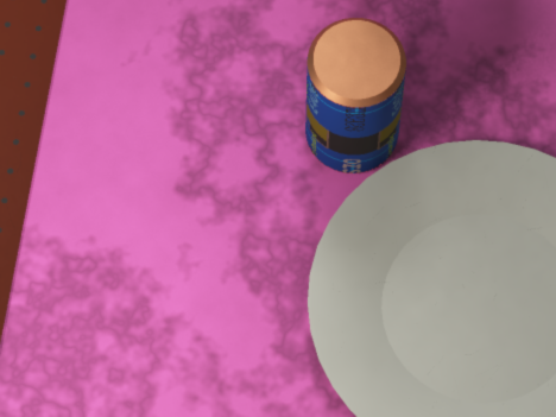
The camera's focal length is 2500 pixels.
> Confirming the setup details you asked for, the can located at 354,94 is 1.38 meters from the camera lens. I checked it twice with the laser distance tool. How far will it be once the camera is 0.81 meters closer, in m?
0.57 meters
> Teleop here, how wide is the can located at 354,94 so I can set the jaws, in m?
~0.05 meters
